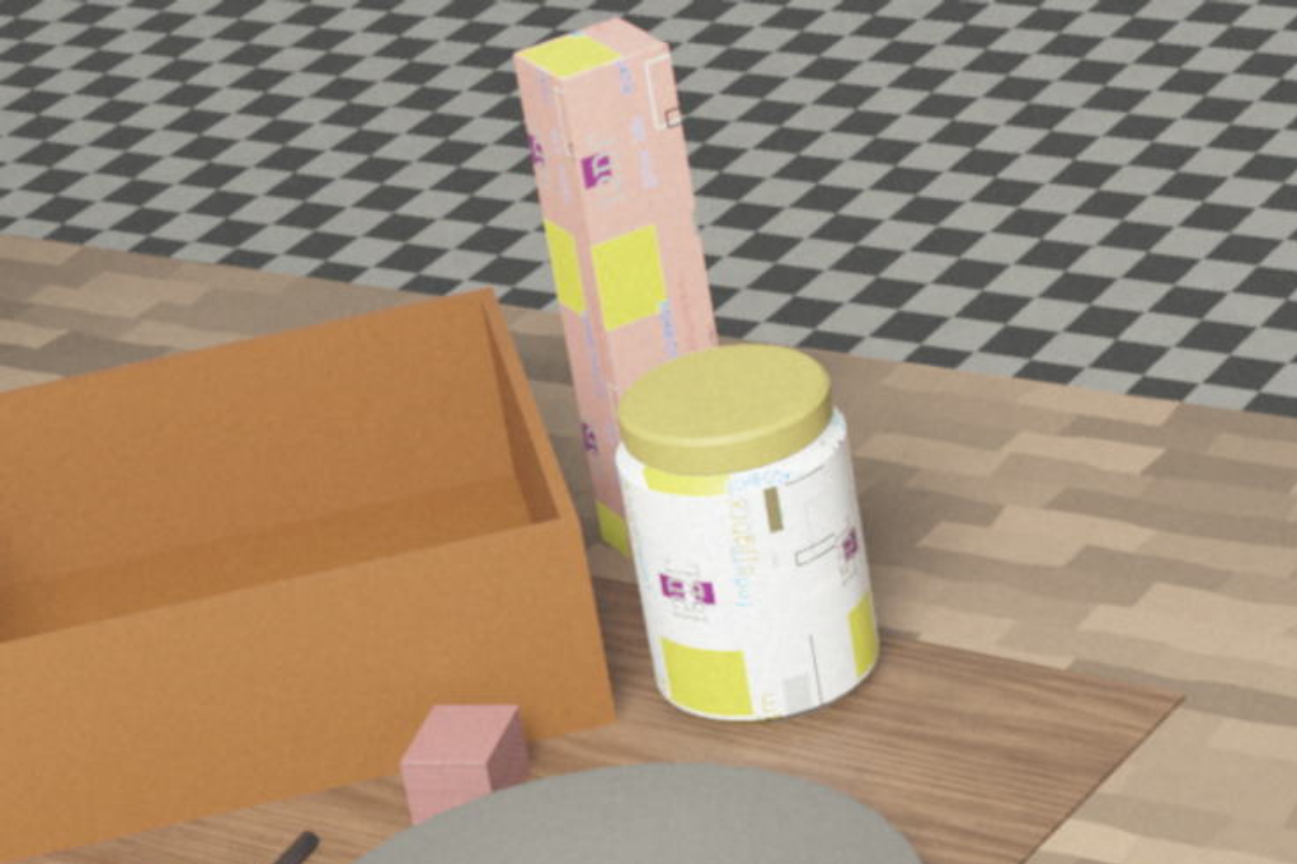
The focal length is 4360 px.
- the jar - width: 8 centimetres
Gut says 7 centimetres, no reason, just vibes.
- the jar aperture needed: 8 centimetres
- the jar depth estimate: 150 centimetres
